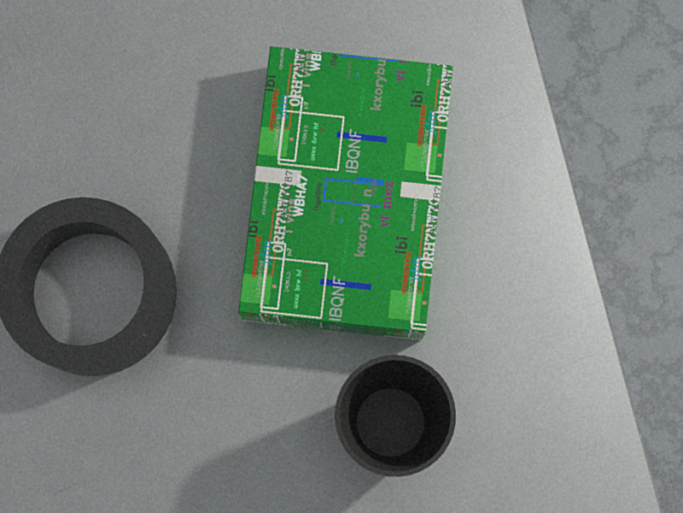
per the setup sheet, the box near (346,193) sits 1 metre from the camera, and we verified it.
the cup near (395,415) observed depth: 1.026 metres.
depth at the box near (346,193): 1 metre.
